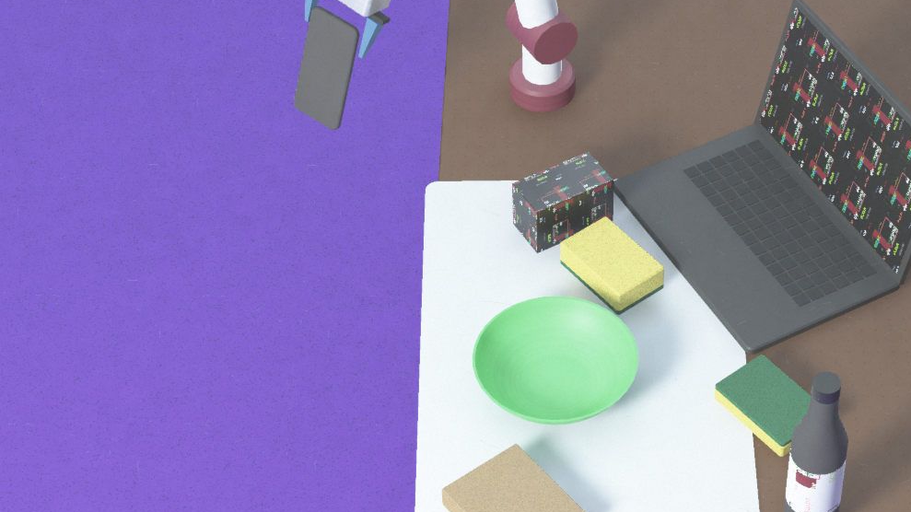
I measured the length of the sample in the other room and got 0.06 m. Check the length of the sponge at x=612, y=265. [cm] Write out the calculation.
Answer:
Depth: about 285.4 cm
Endpoints: (577, 233), (647, 297)
Span in the image = sqrt((647 - 577)^2 + (297 - 233)^2) = 95 px
Focal length: about 2400 px
Actual span = depth * span in the image / focal length = 285.4 * 95 / 2400 = 11.3 cm
